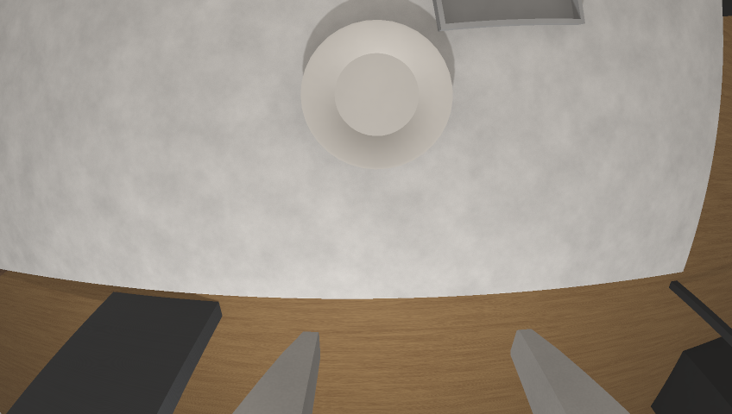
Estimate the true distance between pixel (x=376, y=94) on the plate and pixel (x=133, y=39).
Somewhere around 12.6in.
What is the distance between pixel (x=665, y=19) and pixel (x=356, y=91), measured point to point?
Estimated: 18in.
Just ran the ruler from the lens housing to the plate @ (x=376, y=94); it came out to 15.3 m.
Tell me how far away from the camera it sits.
15.3 m can't be right. It looks like about 15.3in.
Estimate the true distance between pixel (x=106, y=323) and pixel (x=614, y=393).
It comes to 115.5in.
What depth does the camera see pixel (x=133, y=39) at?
Its depth is about 14.2in.
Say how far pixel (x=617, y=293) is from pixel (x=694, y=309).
About 18.9in.
